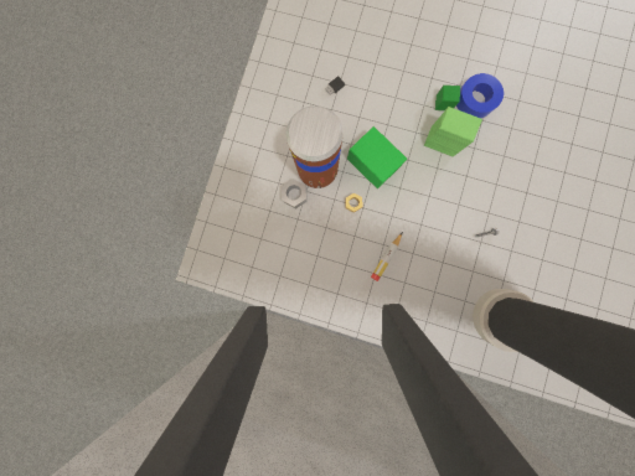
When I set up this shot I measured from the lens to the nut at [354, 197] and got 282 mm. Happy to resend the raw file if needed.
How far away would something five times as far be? It works out to 1410 mm.
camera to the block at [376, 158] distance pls 261 mm.
